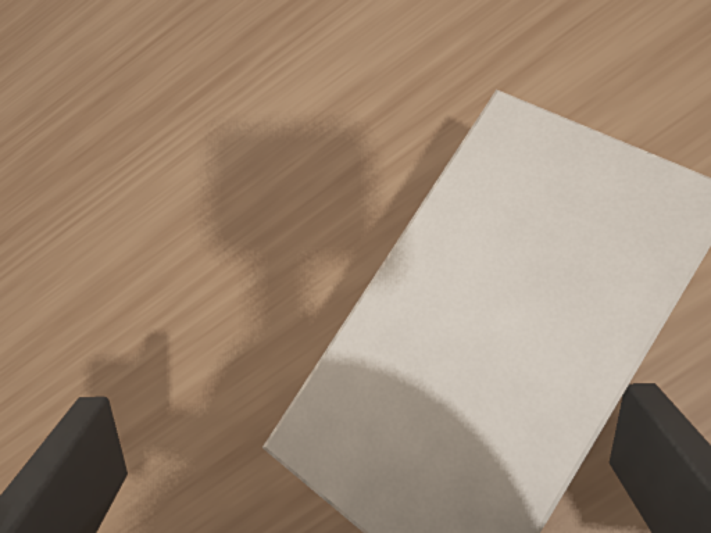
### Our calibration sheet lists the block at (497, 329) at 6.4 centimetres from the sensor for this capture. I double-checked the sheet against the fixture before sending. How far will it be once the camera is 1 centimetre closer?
5.4 centimetres

